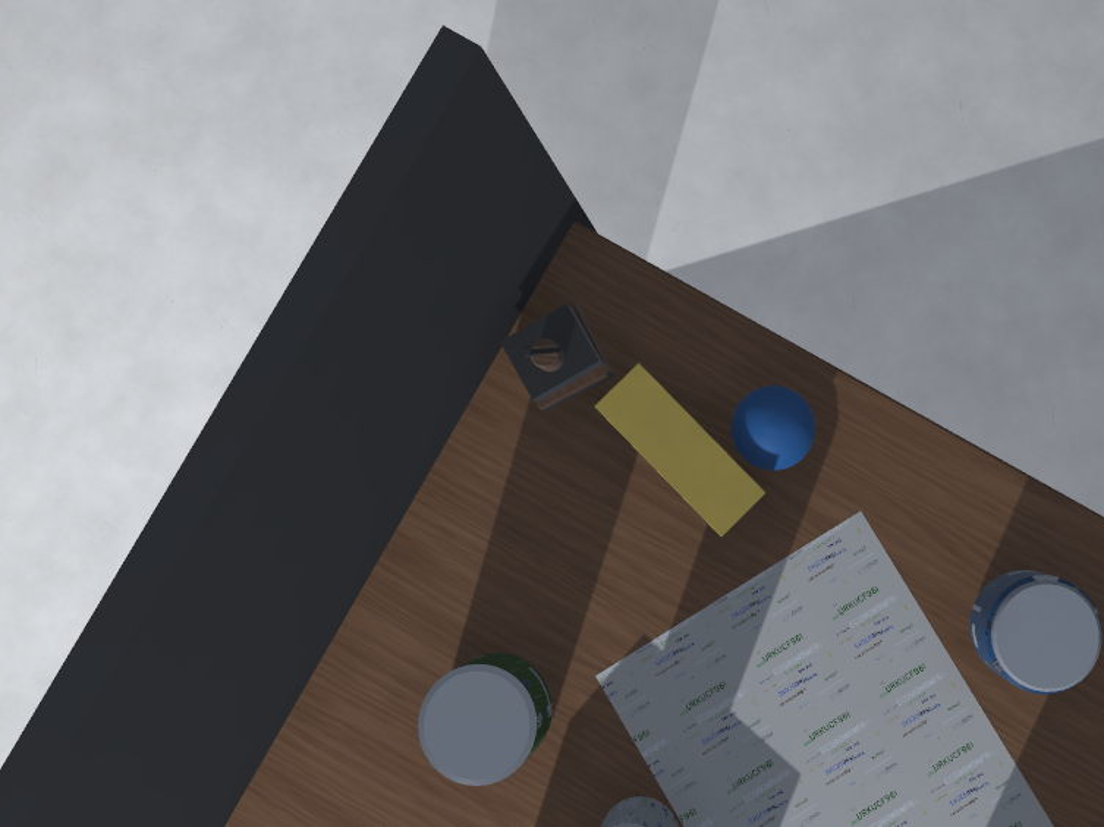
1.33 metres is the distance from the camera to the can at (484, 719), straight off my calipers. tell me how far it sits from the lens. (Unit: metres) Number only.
1.33
